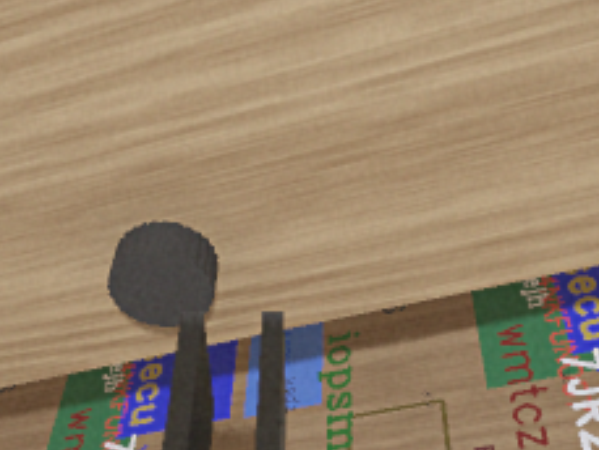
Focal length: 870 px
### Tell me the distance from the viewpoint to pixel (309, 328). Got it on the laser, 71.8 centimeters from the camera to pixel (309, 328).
71.8 centimeters.

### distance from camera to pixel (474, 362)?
63.8 centimeters.

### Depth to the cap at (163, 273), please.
37.5 centimeters.

